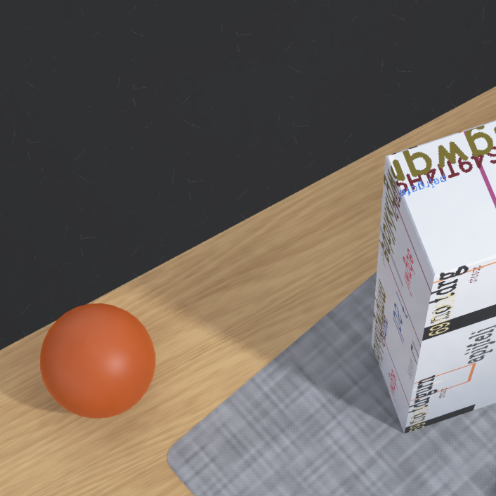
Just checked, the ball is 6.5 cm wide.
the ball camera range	78.4 cm
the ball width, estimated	6.5 cm
